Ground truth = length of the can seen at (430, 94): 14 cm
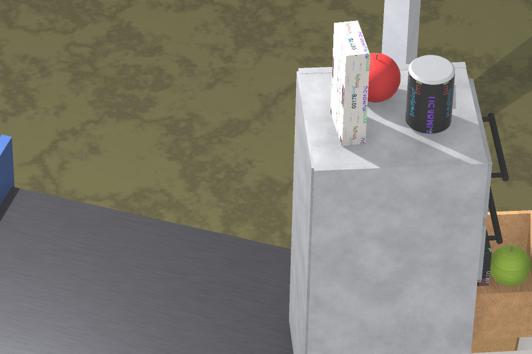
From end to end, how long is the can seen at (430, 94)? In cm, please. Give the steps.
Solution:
Physical size = 14.0 cm (from the question)
There's nothing to calculate: the length is 14.0 cm.
